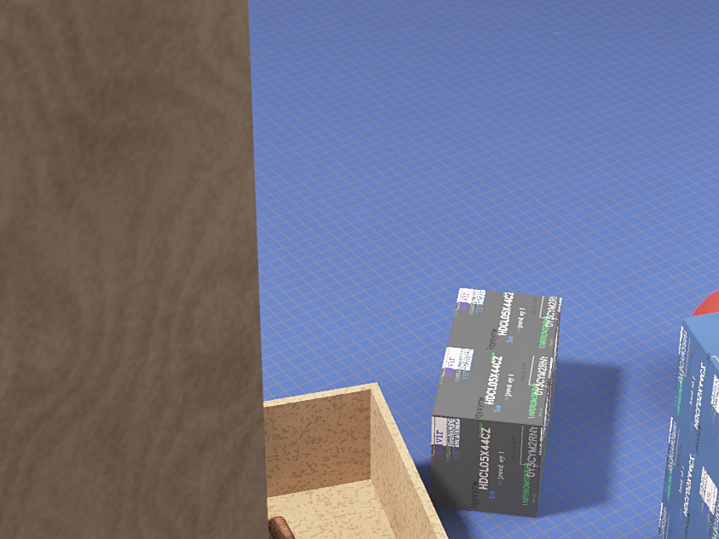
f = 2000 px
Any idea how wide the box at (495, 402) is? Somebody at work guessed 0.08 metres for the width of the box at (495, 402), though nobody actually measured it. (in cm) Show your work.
Depth ≈ 121.3 cm
Endpoints: (436, 395), (552, 408)
Span in pixels = √((552 − 436)² + (408 − 395)²) = 117 px
Physical span = depth × span in pixels / focal length = 121.3 × 117 / 2000 = 7.1 cm
